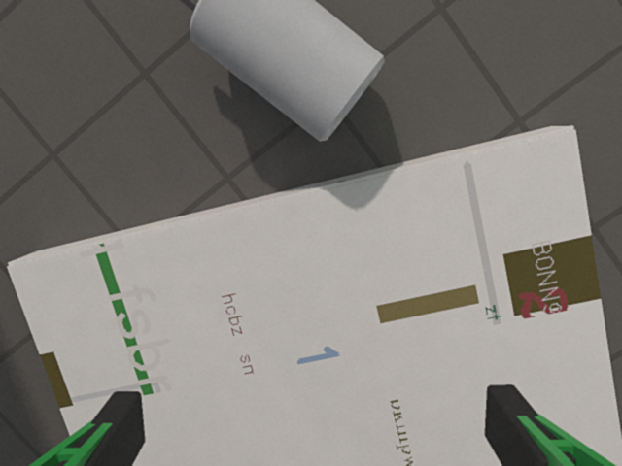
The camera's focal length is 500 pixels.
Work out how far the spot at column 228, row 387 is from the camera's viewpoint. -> 160 millimetres
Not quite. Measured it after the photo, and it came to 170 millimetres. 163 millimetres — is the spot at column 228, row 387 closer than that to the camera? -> No
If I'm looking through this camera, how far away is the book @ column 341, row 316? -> 162 millimetres
